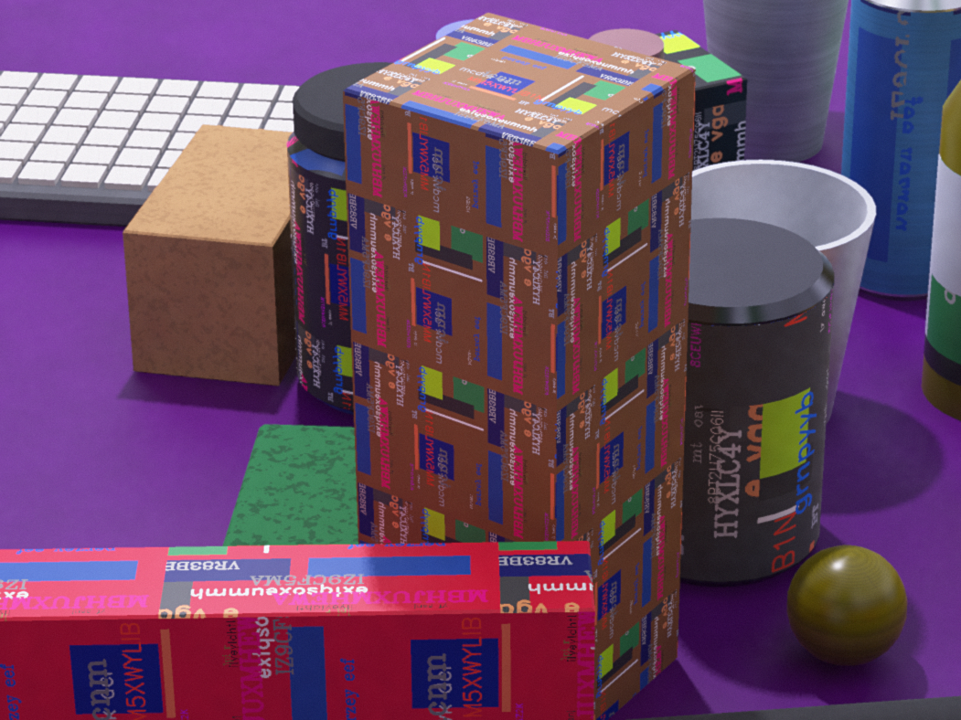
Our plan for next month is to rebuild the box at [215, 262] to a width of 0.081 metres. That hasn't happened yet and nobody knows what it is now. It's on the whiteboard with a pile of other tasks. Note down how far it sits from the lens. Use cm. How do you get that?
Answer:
True size: about 6.3 cm
Opposite edges: (125, 257), (291, 254)
Size in the image = sqrt((291 - 125)^2 + (257 - 254)^2) = 166 px
Focal length: about 2850 px
Distance = focal length * true size / size in the image = 2850 * 6.3 / 166 = 108.2 cm
